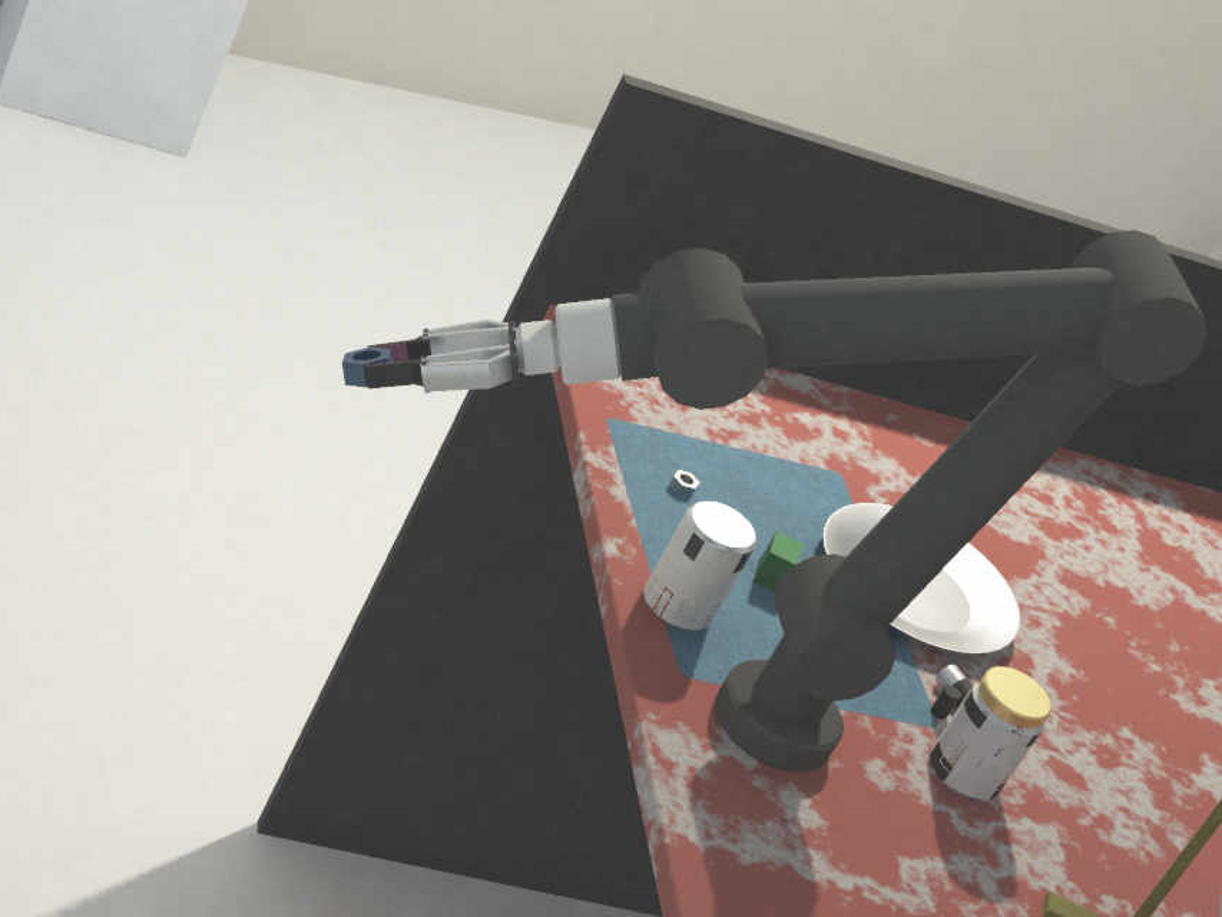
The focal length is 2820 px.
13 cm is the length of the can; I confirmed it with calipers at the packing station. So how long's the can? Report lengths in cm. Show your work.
Physical span ≈ 13.0 cm (given)
Answer: 13.0 cm
